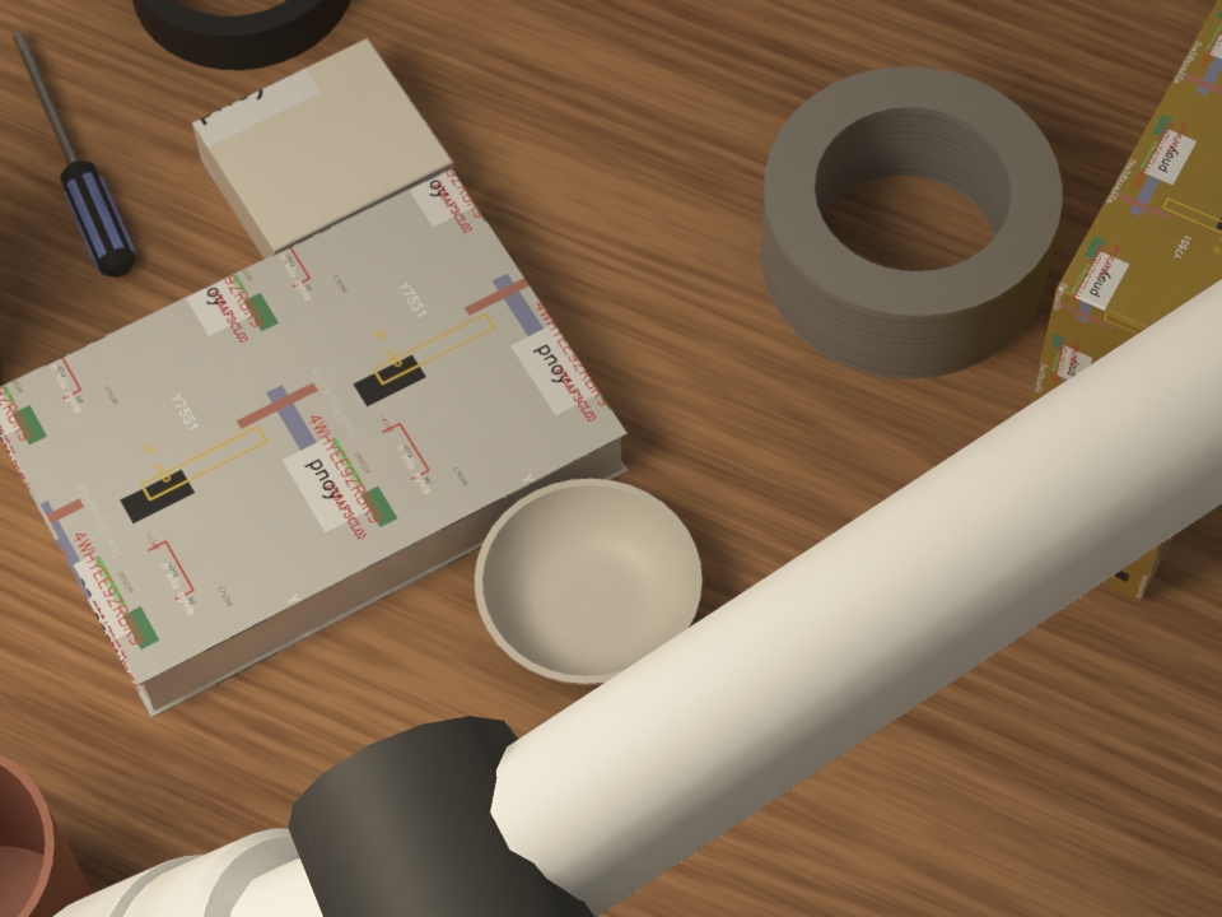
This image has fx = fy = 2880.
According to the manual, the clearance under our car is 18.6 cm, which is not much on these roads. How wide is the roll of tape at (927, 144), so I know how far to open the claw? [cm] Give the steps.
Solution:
Depth ≈ 110.6 cm
Opposite edges: (762, 214), (1056, 230)
Size in the image = √((1056 − 762)² + (230 − 214)²) = 294 px
True size = depth × size in the image / focal length = 110.6 × 294 / 2880 = 11.3 cm
